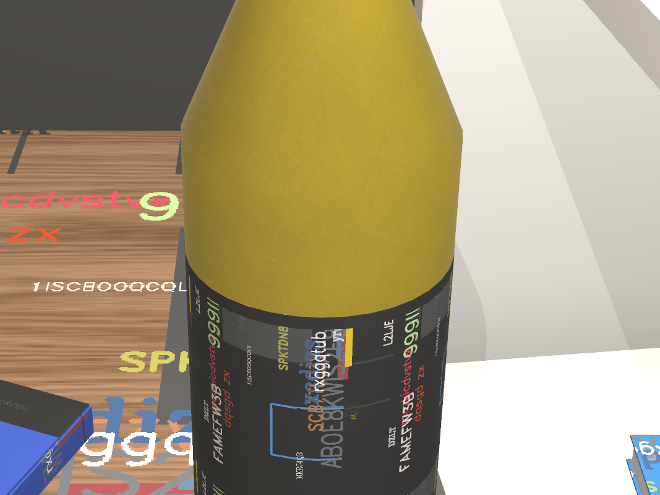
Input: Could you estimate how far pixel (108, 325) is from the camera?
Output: 24.3 inches
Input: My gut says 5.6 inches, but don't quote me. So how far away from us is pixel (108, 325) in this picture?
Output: 24.3 inches
